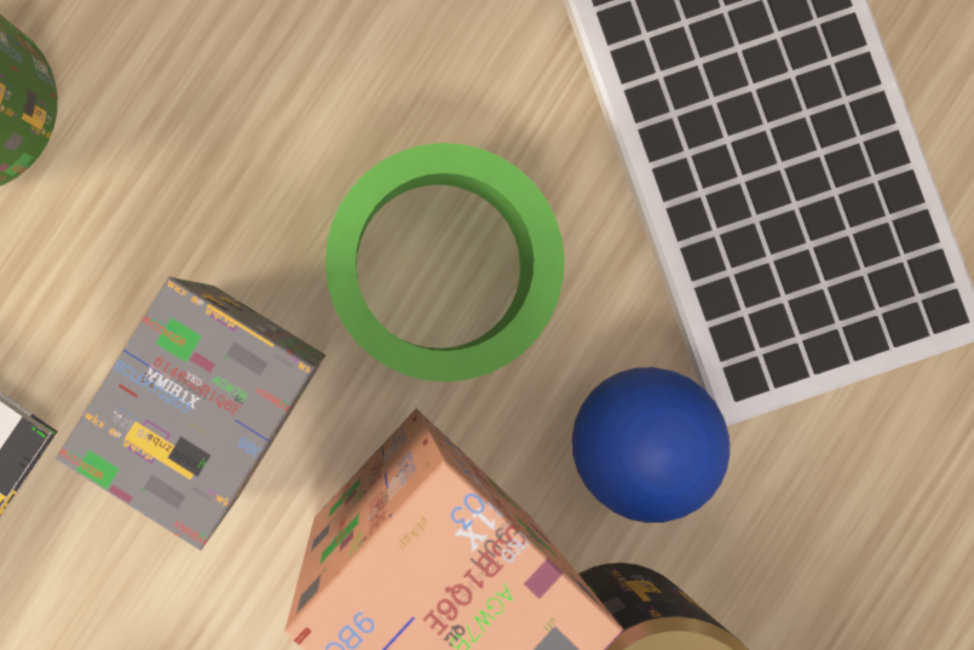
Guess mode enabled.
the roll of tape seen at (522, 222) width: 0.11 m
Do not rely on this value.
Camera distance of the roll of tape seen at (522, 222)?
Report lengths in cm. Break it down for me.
Real size ≈ 10.1 cm
Endpoints: (338, 315), (551, 209)
Size in the image = √((551 - 338)² + (315 - 209)²) = 238 px
Focal length ≈ 1230 px
Depth = focal length × real size / size in the image = 1230 × 10.1 / 238 = 52.2 cm
